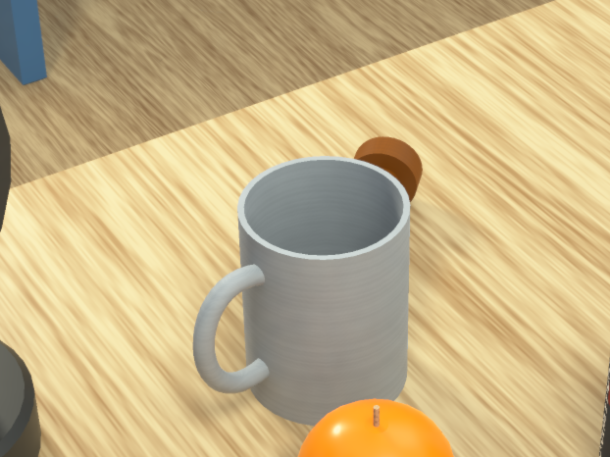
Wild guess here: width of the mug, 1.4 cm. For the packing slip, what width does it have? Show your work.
Distance from the camera ≈ 79.5 cm
Edge pixels: (212, 288), (408, 292)
Size in the image = √((408 − 212)² + (292 − 288)²) = 196 px
Focal length ≈ 1770 px
Actual size = distance from the camera × size in the image / focal length = 79.5 × 196 / 1770 = 8.8 cm
